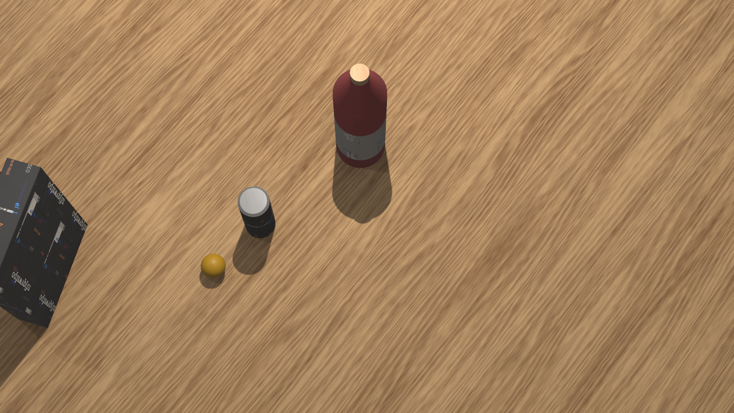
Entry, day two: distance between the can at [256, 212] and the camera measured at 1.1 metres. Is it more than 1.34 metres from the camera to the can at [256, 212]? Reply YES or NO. NO
